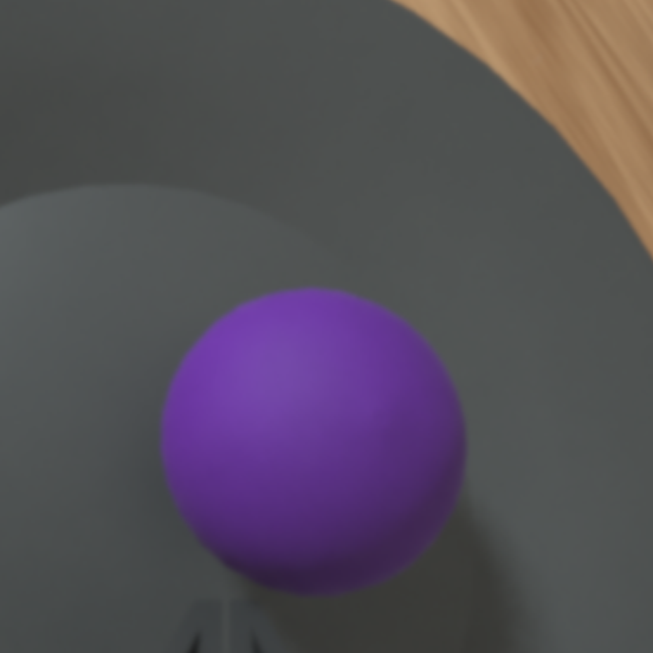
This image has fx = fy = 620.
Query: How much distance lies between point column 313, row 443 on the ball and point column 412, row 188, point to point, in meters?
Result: Roughly 0.077 m in a straight line.
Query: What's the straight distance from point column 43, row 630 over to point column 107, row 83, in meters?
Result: Roughly 0.097 m.
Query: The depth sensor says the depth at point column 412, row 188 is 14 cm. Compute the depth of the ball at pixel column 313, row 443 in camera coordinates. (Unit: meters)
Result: It's 0.076 m away.
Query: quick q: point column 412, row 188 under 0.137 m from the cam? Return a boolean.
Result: false
